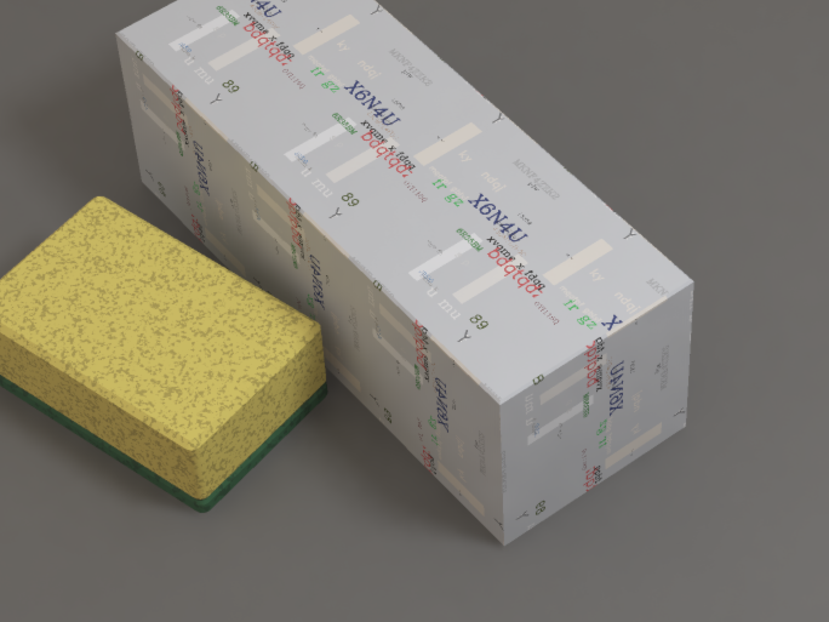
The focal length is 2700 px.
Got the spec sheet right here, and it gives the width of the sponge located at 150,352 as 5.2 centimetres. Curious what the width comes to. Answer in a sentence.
For the sponge located at 150,352, the width is 5.2 centimetres.

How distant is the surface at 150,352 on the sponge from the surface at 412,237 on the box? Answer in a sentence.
The 3D distance between the surface at 412,237 on the box and the surface at 150,352 on the sponge comes to 6.9 centimetres.

